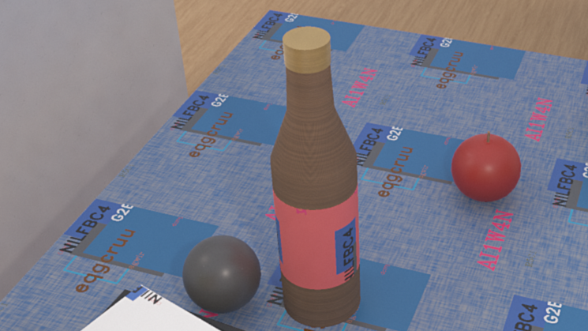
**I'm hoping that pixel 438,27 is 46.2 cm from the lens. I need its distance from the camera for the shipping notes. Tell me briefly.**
Estimated at 295.2 cm.

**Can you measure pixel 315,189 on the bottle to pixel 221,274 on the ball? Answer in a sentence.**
The distance is about 11 cm.

